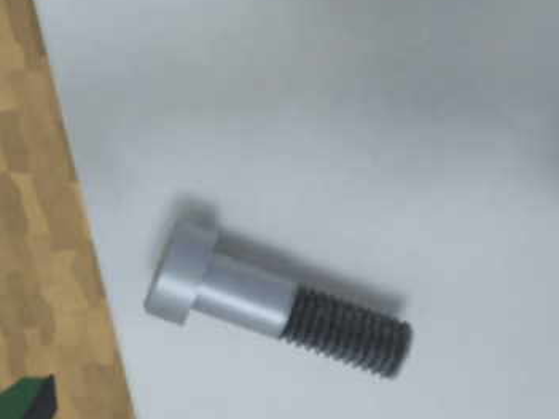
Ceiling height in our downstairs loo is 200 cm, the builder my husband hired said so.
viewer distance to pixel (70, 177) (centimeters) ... 93
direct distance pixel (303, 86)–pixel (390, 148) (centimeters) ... 3
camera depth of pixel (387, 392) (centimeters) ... 22
